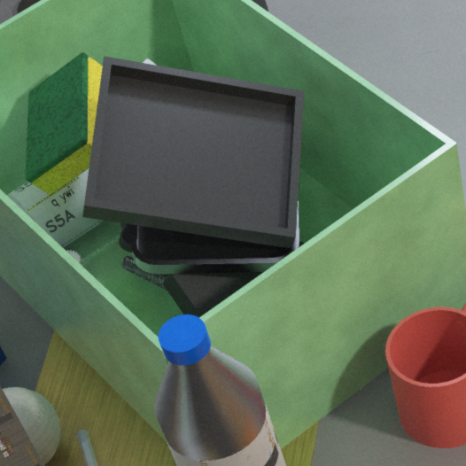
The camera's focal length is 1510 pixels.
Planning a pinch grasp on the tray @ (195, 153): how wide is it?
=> 14.9 cm
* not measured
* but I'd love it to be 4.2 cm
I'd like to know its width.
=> 14.9 cm
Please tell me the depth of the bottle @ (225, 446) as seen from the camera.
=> 96.8 cm
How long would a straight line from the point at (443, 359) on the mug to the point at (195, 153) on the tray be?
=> 24 cm
